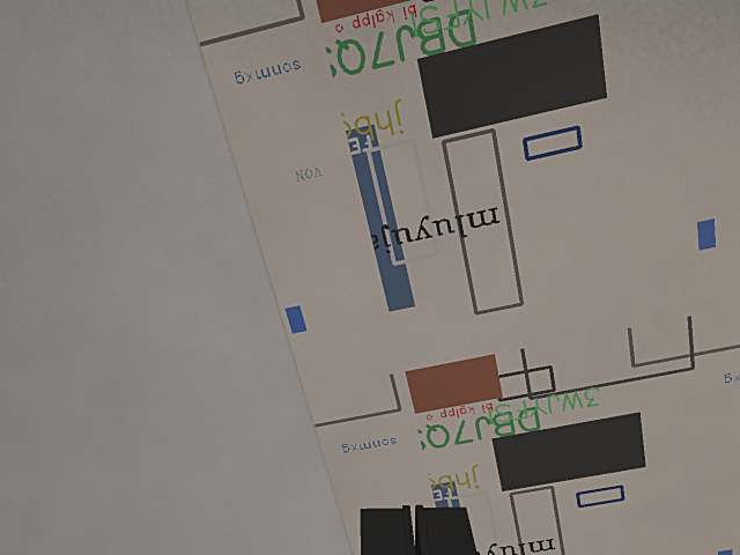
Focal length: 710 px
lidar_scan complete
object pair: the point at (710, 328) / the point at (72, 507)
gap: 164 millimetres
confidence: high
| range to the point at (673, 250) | 156 millimetres |
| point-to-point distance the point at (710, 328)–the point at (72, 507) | 164 millimetres |
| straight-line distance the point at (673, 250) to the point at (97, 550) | 164 millimetres |
